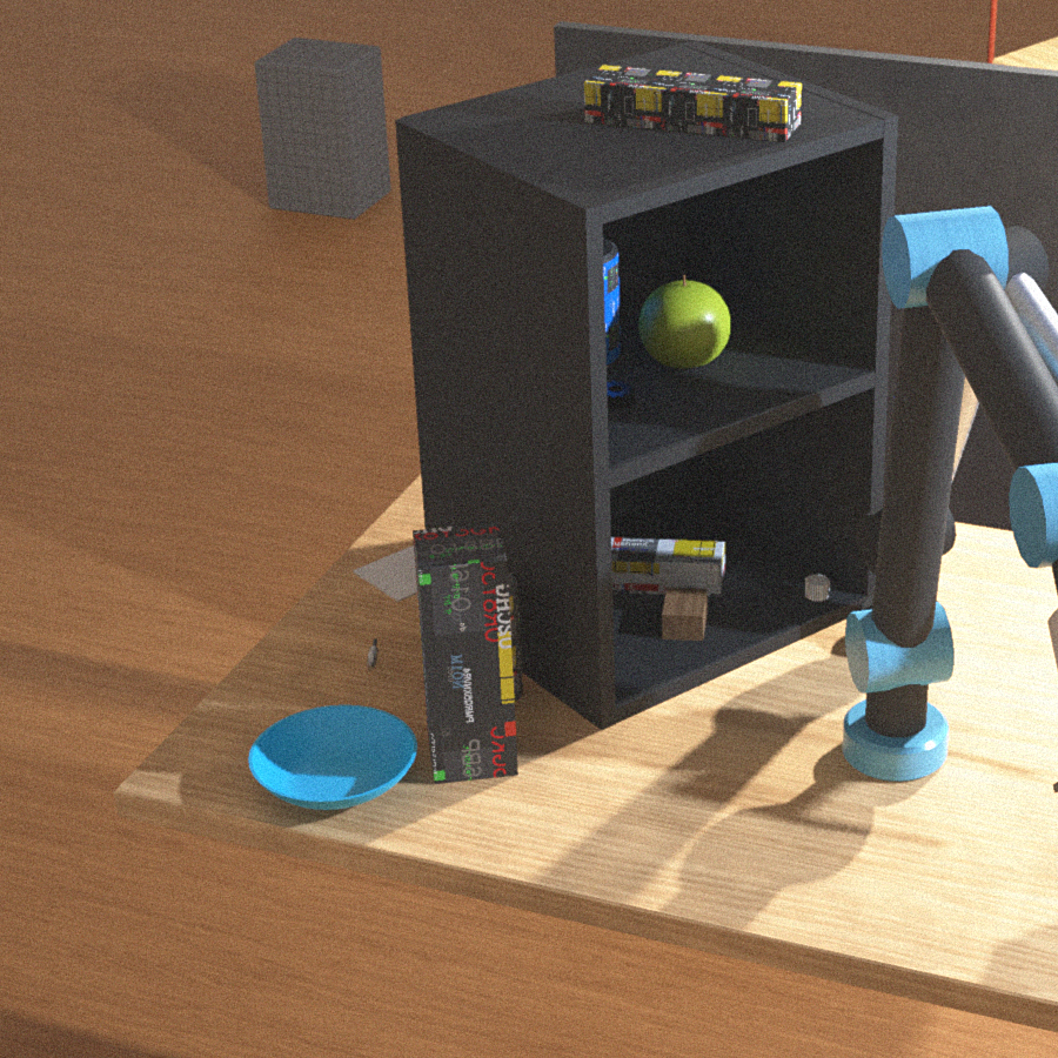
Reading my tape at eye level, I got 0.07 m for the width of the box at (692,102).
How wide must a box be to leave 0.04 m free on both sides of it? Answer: That comes to 0.15 m.
